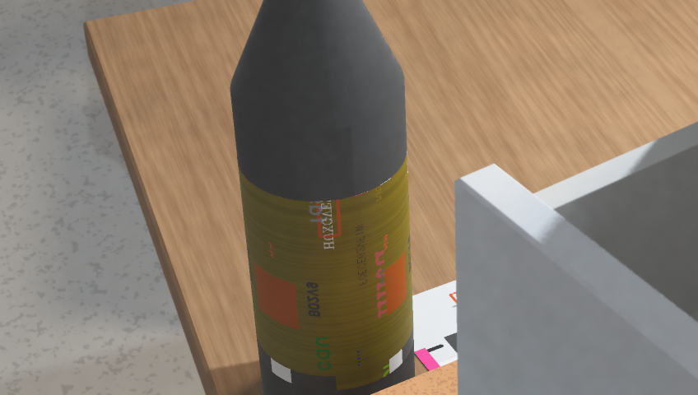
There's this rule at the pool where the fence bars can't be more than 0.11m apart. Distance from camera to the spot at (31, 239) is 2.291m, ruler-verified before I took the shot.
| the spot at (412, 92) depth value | 1.066m. |
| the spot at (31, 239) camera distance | 2.291m. |
